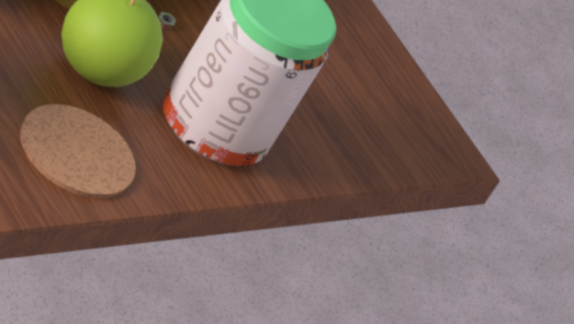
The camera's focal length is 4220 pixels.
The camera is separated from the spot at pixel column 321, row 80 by 11 feet.
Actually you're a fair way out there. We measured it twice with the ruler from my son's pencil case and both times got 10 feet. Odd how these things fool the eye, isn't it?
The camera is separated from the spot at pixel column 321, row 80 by 10 feet.
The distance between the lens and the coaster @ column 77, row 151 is 9 feet.
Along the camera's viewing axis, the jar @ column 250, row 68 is 9 feet out.
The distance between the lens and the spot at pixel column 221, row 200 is 10 feet.
